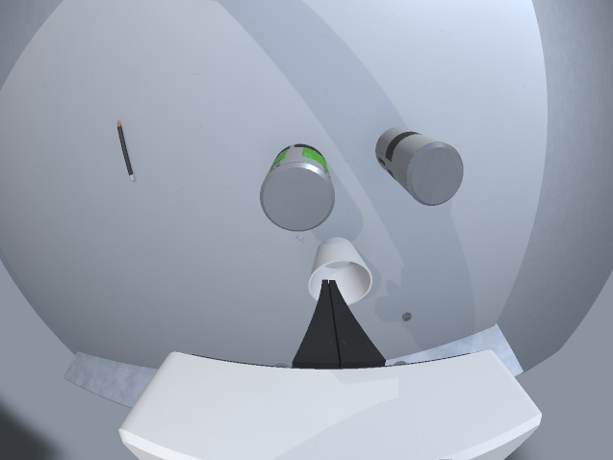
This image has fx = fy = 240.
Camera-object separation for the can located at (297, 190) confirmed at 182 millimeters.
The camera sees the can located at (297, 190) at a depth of 182 millimeters.
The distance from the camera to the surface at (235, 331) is 414 millimeters.
